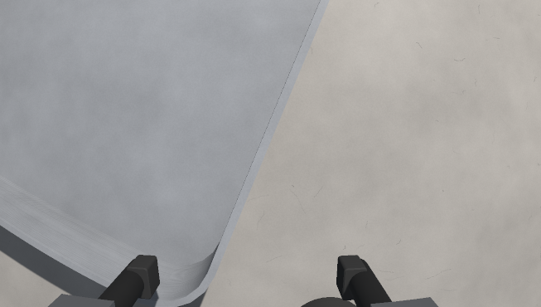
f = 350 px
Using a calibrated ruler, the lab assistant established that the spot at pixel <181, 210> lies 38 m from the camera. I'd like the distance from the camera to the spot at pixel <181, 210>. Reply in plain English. It looks closer to 0.211 m, so I'd double-check that 38 m.
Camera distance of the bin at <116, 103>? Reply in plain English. About 0.205 m.
